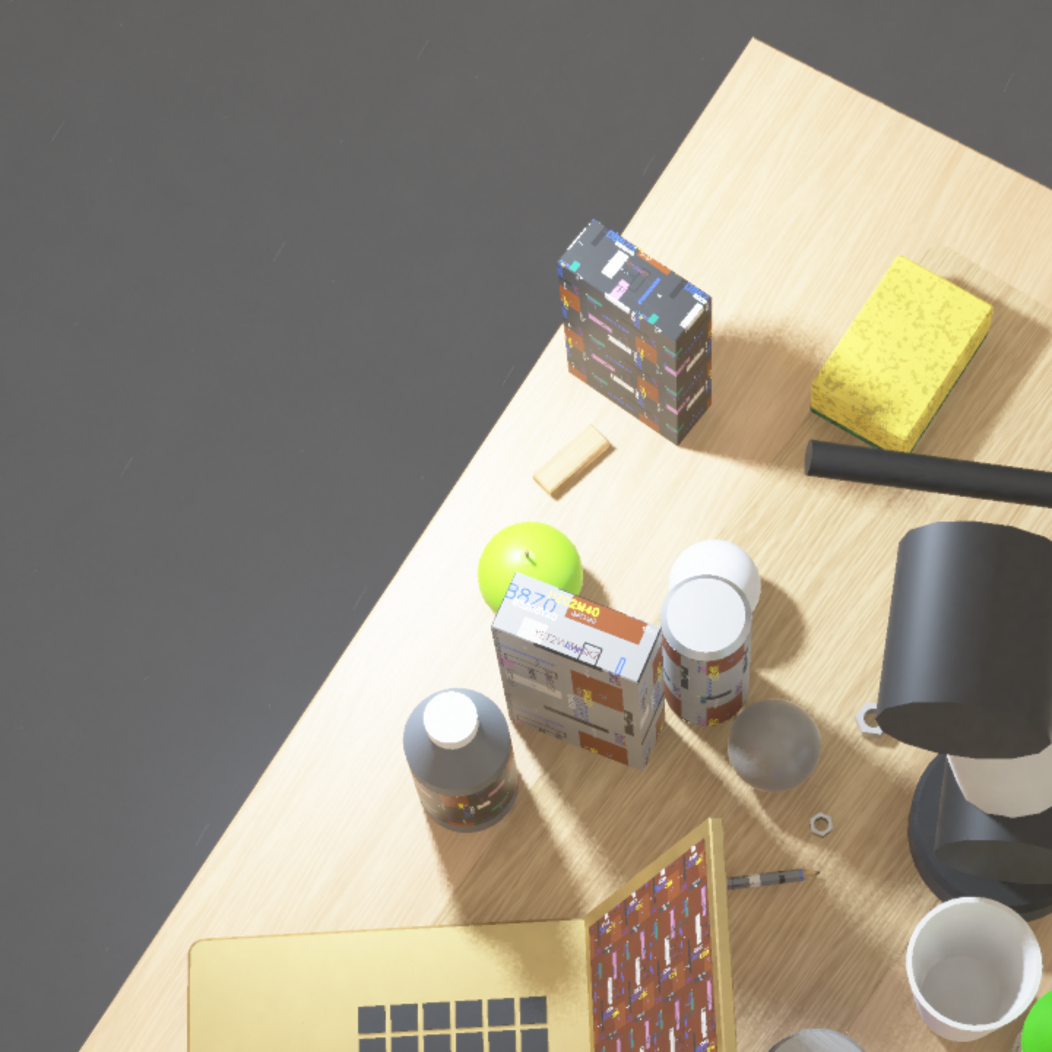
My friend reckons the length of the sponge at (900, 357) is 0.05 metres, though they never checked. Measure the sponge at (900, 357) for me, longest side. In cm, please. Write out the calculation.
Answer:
Distance from the camera ≈ 184.9 cm
Opposite edges: (852, 432), (950, 282)
Size in pixels = √((950 - 852)² + (432 - 282)²) = 179 px
Focal length ≈ 2920 px
Physical size = distance from the camera × size in pixels / focal length = 184.9 × 179 / 2920 = 11.3 cm
